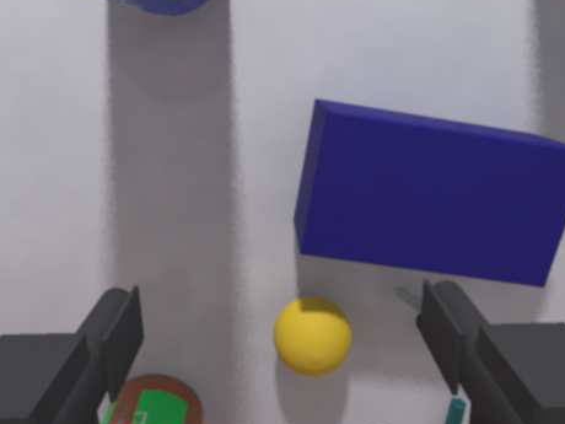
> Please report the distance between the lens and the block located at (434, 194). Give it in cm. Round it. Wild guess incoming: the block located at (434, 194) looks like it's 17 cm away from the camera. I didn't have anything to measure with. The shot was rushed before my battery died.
21
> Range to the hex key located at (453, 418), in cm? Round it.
29
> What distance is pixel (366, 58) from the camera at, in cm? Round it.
23
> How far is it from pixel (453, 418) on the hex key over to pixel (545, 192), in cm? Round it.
15
